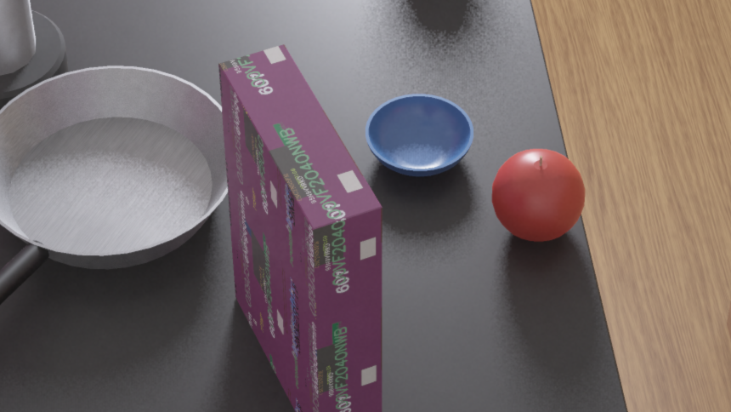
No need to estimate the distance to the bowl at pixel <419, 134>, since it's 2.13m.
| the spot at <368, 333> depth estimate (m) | 1.78 |
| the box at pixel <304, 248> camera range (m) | 1.71 |
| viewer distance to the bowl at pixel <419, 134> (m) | 2.13 |
